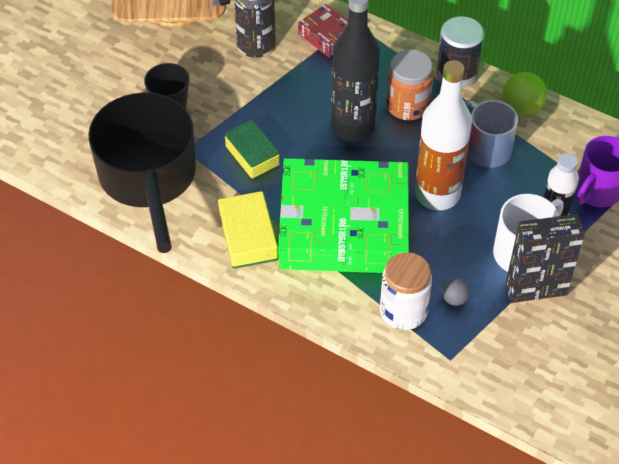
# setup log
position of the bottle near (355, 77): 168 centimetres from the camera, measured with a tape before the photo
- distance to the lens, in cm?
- 168 centimetres.
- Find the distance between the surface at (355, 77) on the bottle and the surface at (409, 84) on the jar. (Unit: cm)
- 10 centimetres.
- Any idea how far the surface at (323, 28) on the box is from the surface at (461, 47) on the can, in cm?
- 22 centimetres.
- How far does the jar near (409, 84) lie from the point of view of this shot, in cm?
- 175 centimetres.
